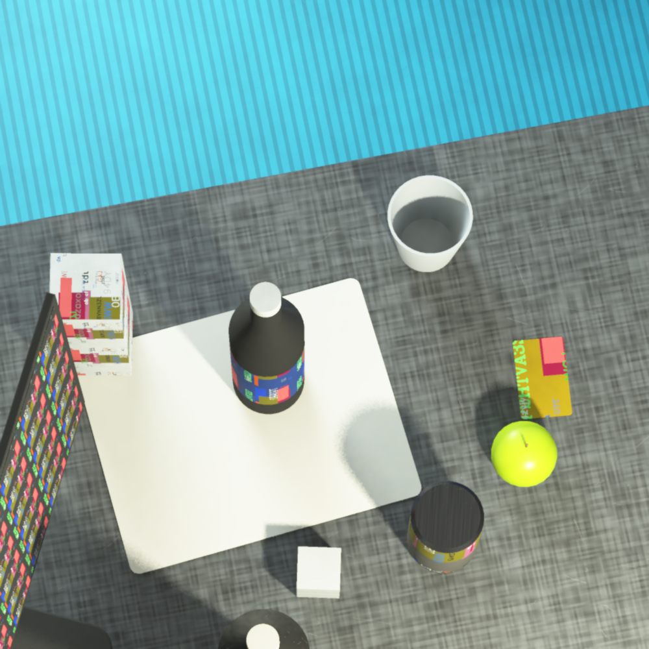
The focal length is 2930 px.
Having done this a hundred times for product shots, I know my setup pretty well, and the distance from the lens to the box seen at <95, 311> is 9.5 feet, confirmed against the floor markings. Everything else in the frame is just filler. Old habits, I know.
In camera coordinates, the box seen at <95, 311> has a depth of 9.5 feet.
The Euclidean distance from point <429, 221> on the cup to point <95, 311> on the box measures 1.4 feet.
